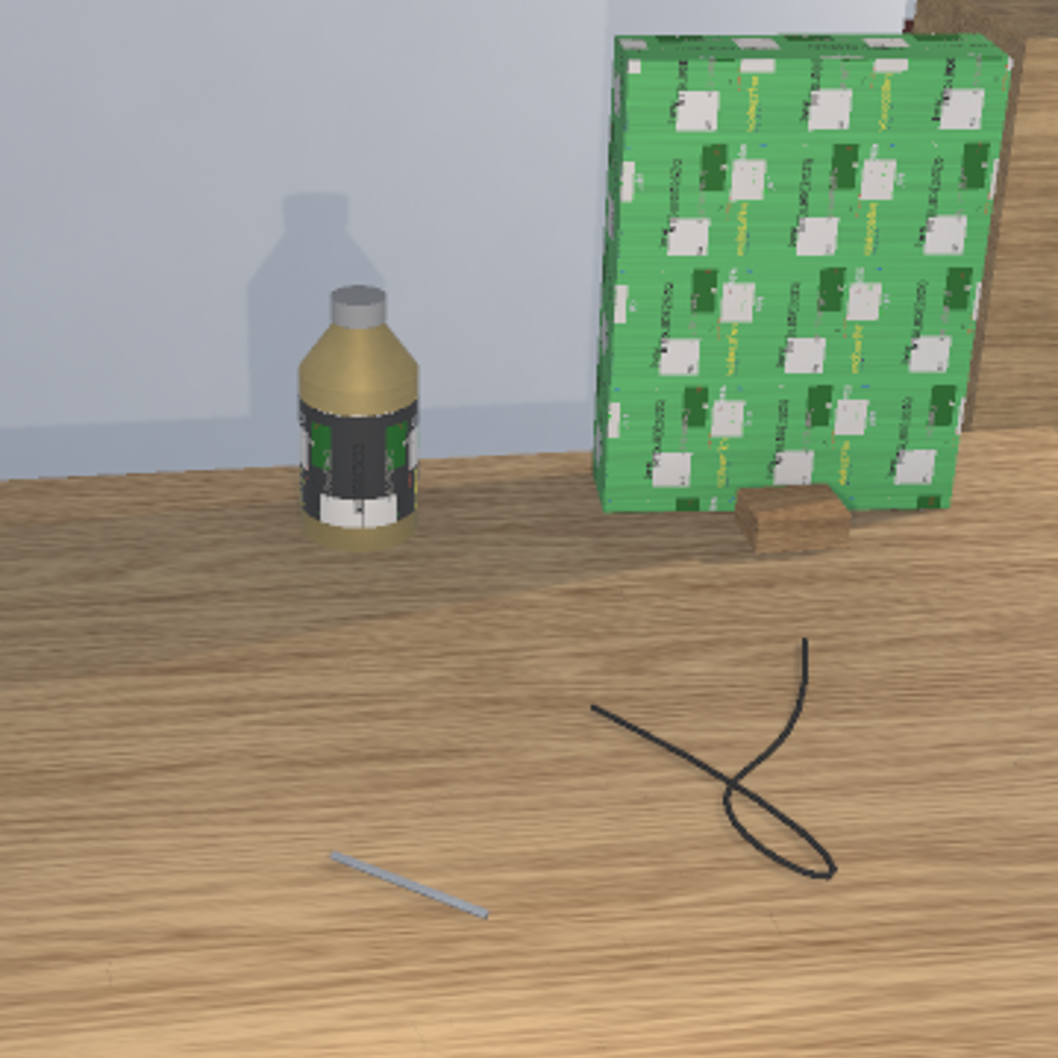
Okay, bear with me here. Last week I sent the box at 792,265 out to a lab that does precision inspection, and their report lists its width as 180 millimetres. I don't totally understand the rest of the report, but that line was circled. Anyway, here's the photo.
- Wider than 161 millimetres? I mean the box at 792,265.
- Yes
